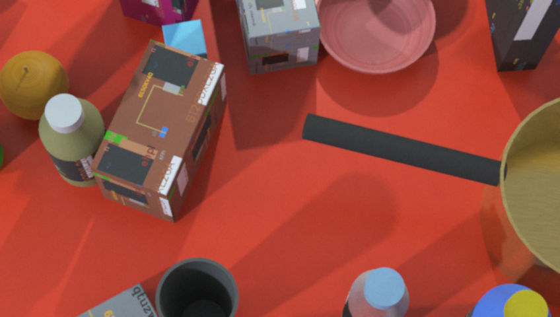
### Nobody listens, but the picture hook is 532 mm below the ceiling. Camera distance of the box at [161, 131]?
The depth is 864 mm.

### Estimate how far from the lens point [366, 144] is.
Somewhere near 831 mm.

